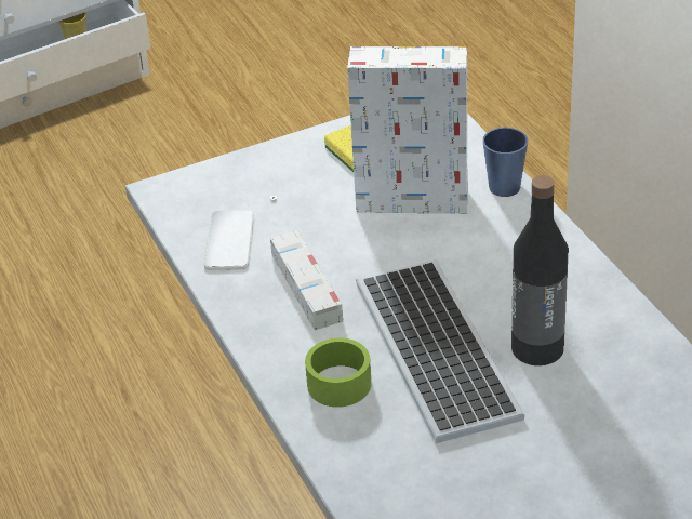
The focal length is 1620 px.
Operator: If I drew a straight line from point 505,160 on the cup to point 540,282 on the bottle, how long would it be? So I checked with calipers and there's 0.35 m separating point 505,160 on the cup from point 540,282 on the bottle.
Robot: 0.35 m
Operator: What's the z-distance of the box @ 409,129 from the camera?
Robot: 2.2 m
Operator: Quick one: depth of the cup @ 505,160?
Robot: 2.26 m
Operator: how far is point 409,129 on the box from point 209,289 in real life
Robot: 0.35 m
